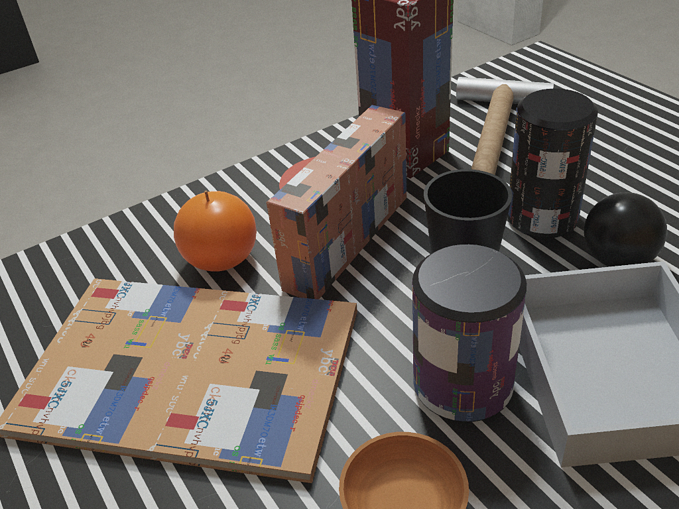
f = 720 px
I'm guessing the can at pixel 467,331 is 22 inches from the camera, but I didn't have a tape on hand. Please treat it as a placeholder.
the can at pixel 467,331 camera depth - 17.7 inches
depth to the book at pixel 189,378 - 21.6 inches
